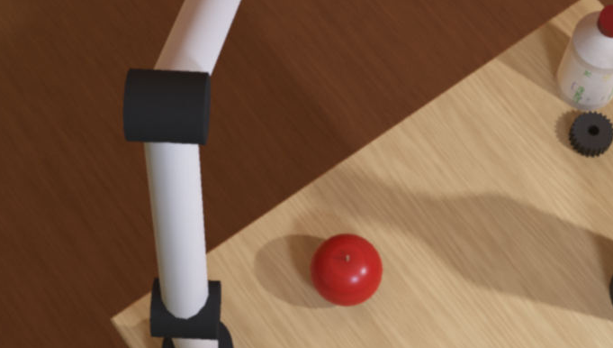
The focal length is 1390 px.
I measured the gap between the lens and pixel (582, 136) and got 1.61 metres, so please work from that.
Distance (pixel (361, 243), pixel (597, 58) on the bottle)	0.33 metres
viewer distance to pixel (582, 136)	1.61 metres
